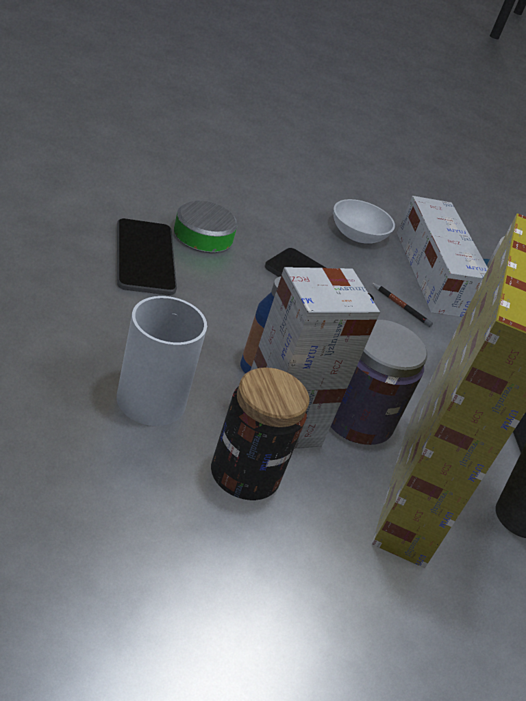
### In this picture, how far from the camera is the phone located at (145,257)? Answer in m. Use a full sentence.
The distance between the lens and the phone located at (145,257) is 1.05m.

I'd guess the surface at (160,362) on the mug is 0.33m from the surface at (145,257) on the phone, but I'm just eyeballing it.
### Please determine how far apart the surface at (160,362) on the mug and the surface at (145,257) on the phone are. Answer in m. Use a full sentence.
Measured in 3D, the distance from the surface at (160,362) on the mug to the surface at (145,257) on the phone is 0.3m.

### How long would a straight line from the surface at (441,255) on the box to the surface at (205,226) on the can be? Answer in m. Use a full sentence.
The straight-line distance between the surface at (441,255) on the box and the surface at (205,226) on the can is 0.33m.

